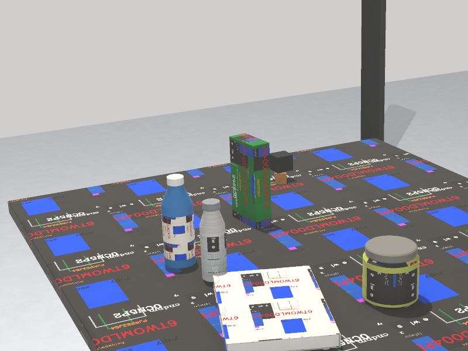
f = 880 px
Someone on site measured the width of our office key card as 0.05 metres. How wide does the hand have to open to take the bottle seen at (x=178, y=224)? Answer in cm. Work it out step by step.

Depth ≈ 155.4 cm
Opposite edges: (162, 222), (193, 220)
Size in the image = √((193 - 162)² + (222 - 220)²) = 31 px
Real size = depth × size in the image / focal length = 155.4 × 31 / 880 = 5.5 cm
